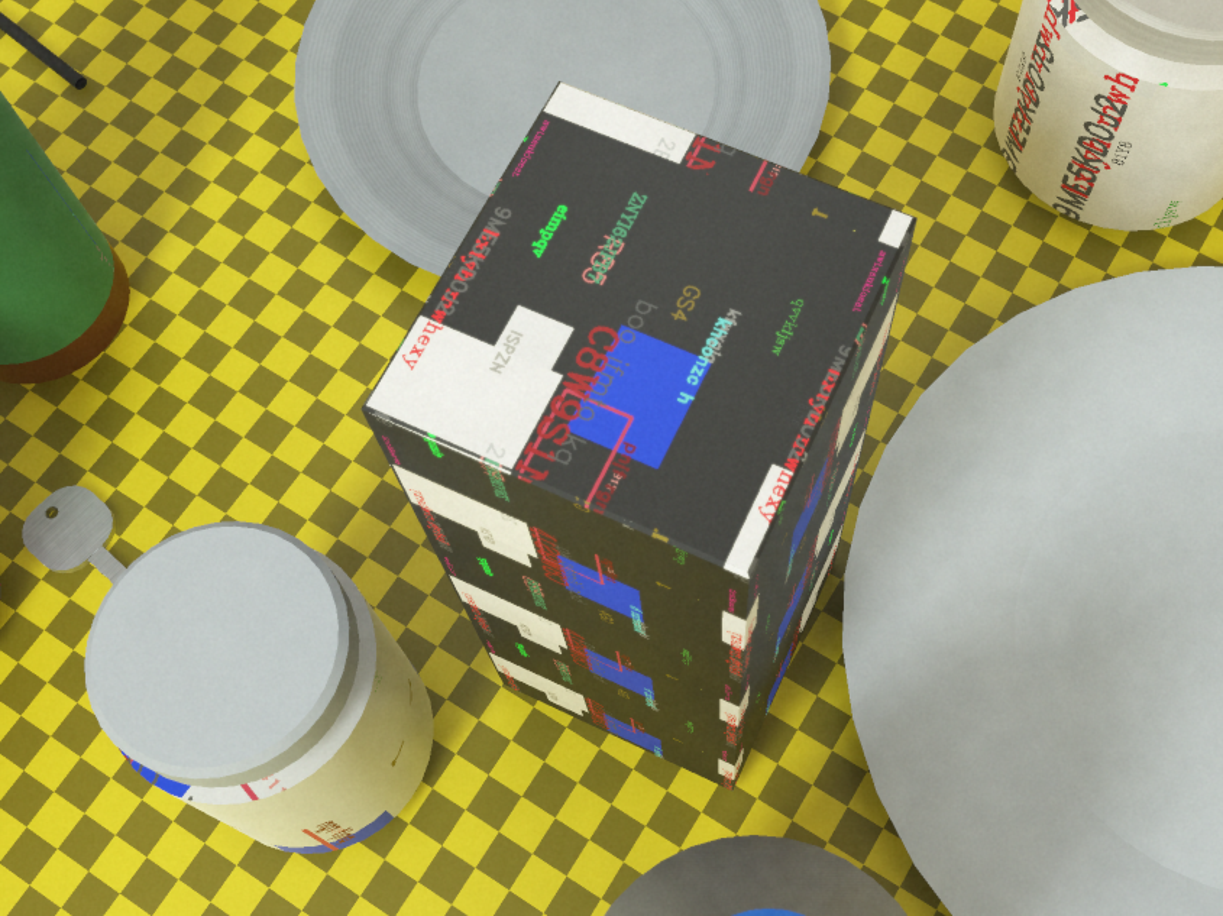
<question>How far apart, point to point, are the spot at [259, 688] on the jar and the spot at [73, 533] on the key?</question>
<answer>0.16 meters</answer>
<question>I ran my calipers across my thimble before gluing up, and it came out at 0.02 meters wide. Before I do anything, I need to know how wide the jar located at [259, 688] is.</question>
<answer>0.063 meters</answer>
